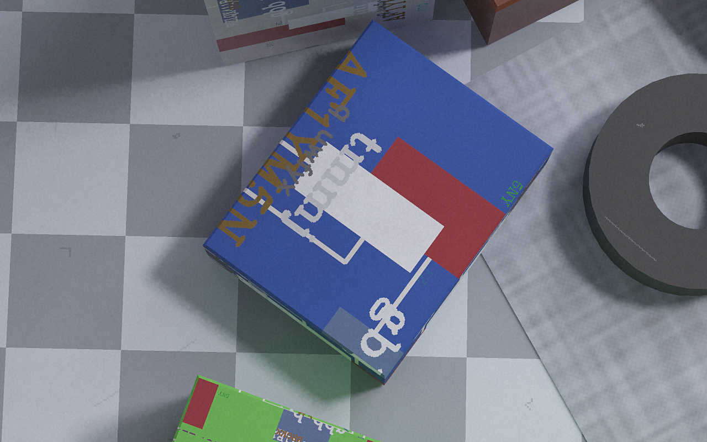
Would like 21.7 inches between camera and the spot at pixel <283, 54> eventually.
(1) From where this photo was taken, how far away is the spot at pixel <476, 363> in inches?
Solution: 26.1
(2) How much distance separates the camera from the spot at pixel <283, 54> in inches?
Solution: 26.8
